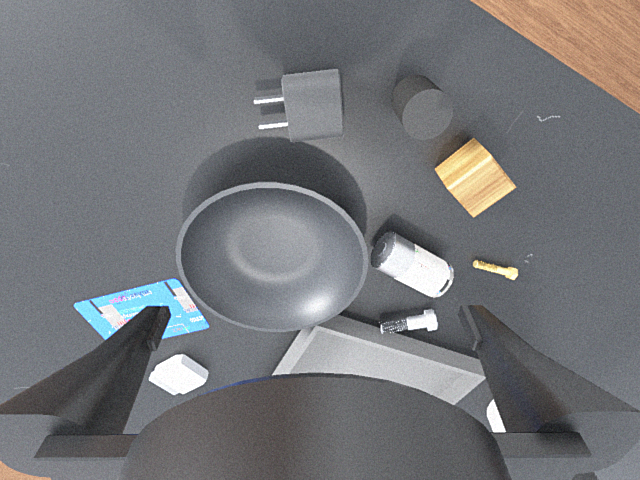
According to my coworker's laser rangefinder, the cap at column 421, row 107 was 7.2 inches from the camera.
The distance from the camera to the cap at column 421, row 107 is 7.2 inches.
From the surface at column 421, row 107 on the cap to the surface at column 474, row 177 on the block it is 2.1 inches.
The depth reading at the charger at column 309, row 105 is 7.6 inches.
